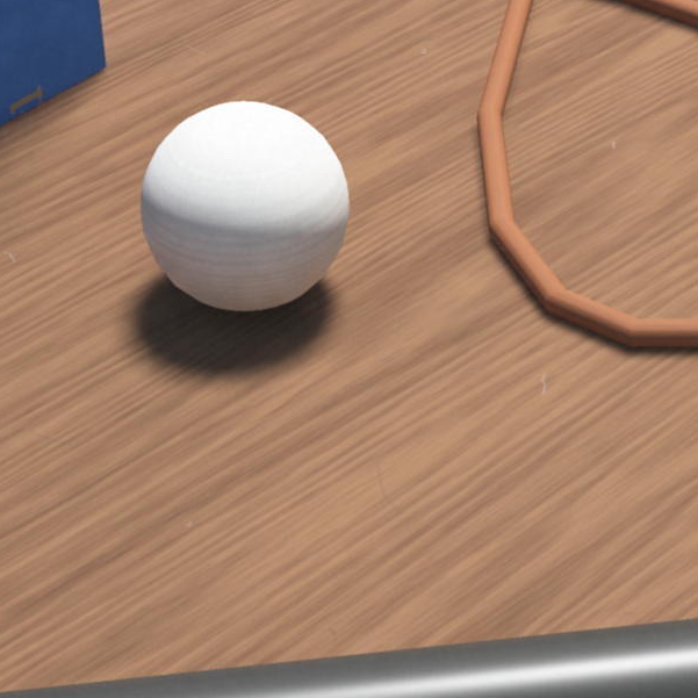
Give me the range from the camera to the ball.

About 17.2 inches

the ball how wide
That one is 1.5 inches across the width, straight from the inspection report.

1.5 inches

